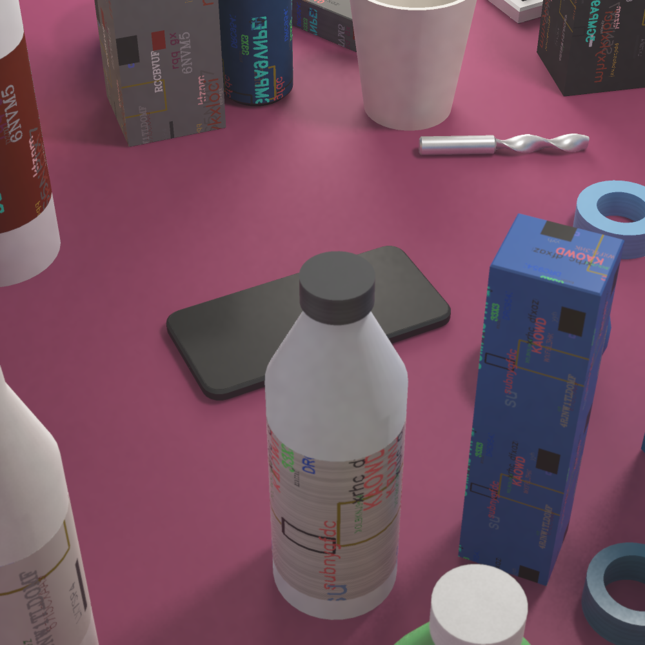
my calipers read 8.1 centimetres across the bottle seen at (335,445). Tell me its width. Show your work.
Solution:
Actual span = 8.1 cm, as given
Answer: 8.1 cm
